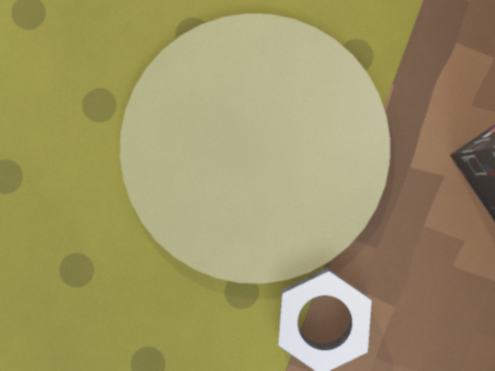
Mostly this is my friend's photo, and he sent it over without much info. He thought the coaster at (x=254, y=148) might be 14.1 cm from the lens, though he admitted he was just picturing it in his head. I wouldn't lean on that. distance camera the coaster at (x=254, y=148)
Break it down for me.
Physical size ≈ 10.1 cm
Edges: (128, 190), (382, 106)
Apparent size = sqrt((382 - 128)^2 + (190 - 106)^2) = 268 px
Focal length ≈ 1060 px
Depth = focal length * physical size / apparent size = 1060 * 10.1 / 268 = 39.9 cm
